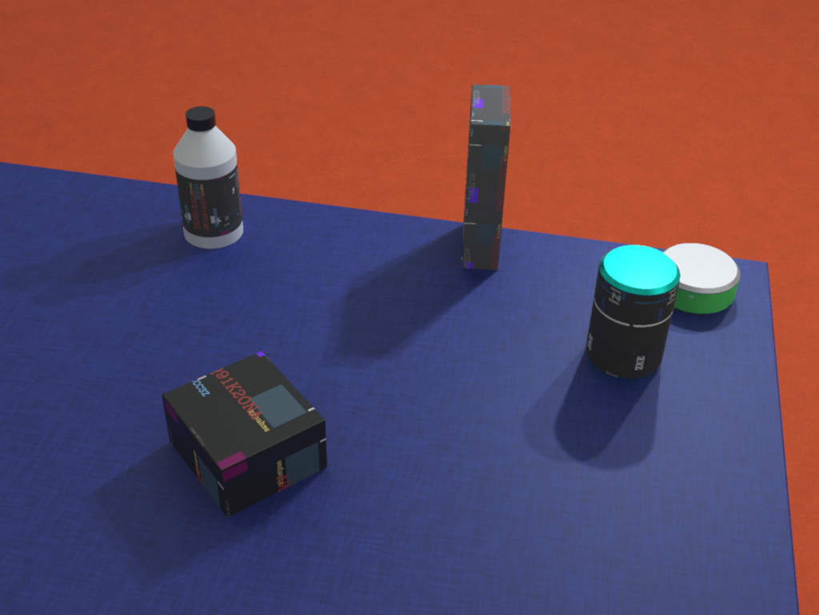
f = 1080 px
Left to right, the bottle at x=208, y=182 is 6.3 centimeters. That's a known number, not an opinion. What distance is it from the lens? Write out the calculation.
Actual span ≈ 6.3 cm (as stated)
Endpoints: (177, 180), (237, 174)
Span in the image = √((237 - 177)² + (180 - 174)²) = 60 px
Depth = focal length × actual span / span in the image = 1080 × 6.3 / 60 = 113.4 cm
